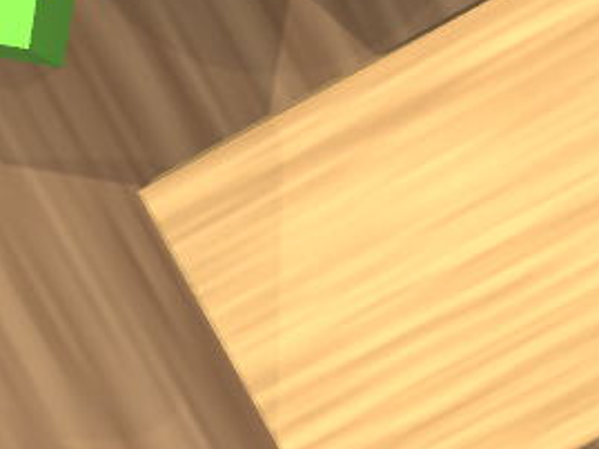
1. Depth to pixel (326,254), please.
13.5 centimetres
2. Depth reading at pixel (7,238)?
21.1 centimetres
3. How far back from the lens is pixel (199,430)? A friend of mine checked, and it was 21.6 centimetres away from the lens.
21.6 centimetres
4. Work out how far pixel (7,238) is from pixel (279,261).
9.2 centimetres
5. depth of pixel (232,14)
21.1 centimetres
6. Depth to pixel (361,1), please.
21.3 centimetres
